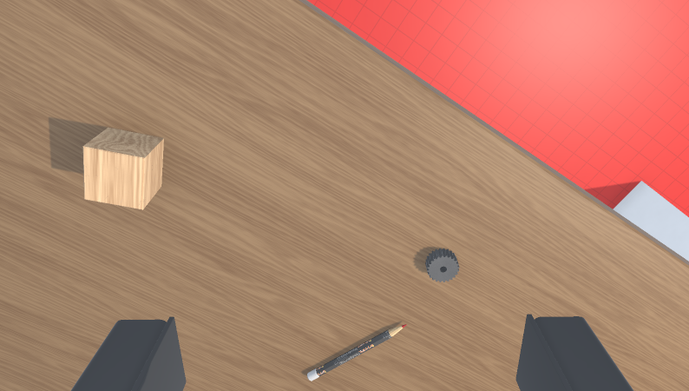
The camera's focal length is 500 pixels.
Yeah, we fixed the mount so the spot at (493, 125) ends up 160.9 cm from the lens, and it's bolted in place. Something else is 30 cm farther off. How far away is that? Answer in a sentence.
Going by the figure you gave, it's 190.9 cm.
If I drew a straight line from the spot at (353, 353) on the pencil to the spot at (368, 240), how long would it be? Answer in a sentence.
The distance from the spot at (353, 353) on the pencil to the spot at (368, 240) is 14.8 cm.
